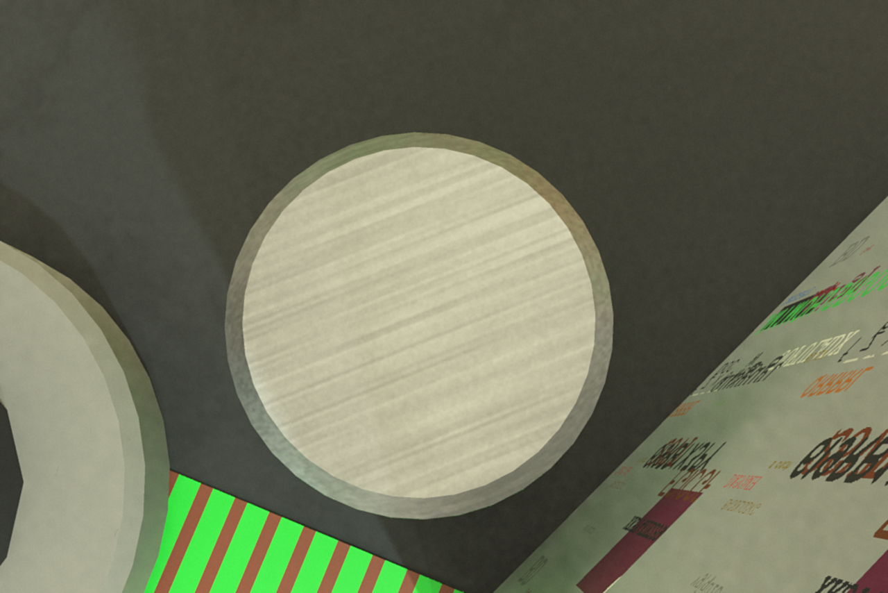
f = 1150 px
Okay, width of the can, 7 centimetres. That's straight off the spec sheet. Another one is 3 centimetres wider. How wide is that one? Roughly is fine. 10 centimetres
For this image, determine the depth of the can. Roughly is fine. 20 centimetres
